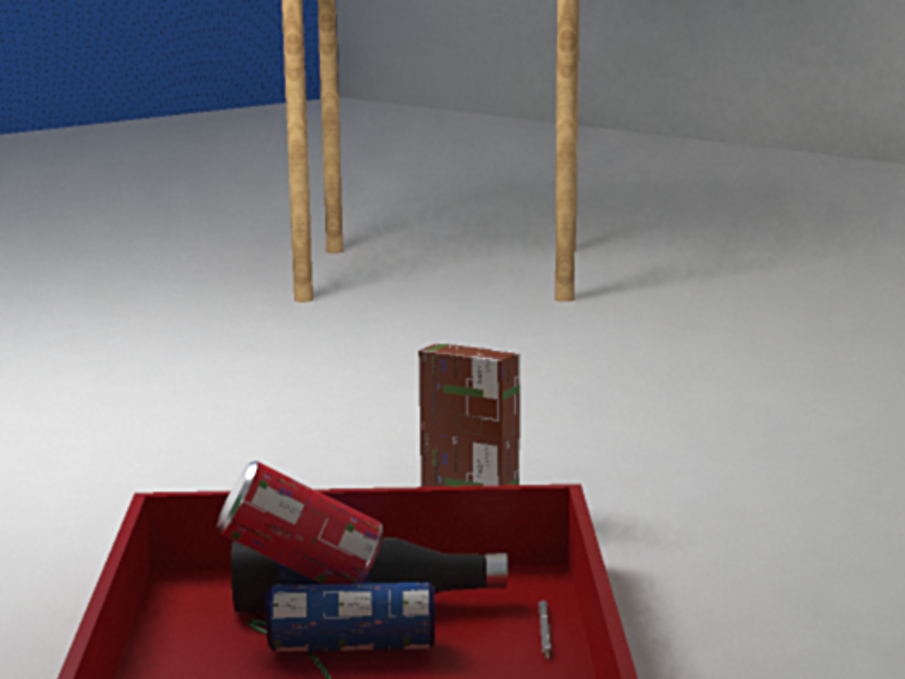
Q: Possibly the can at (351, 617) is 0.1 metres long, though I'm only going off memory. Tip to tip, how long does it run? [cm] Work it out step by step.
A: Distance from the camera ≈ 157.5 cm
Edges: (267, 618), (434, 615)
Apparent size = √((434 − 267)² + (618 − 615)²) = 167 px
Focal length ≈ 2000 px
Real size = distance from the camera × apparent size ÷ focal length = 157.5 × 167 ÷ 2000 = 13.2 cm
